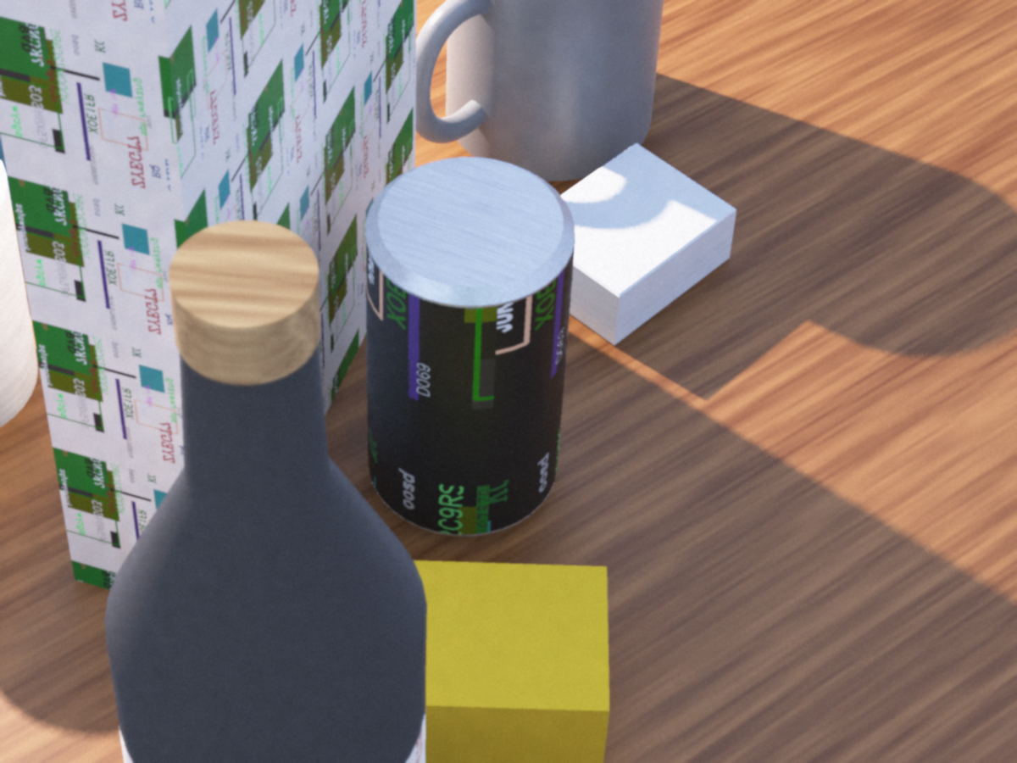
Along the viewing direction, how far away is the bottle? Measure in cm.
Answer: Roughly 51.7 centimeters
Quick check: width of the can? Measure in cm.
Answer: Roughly 6.4 centimeters
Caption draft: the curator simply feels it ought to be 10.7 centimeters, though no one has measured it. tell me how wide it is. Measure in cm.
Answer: Roughly 6.4 centimeters
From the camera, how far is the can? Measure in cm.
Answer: Roughly 73.9 centimeters
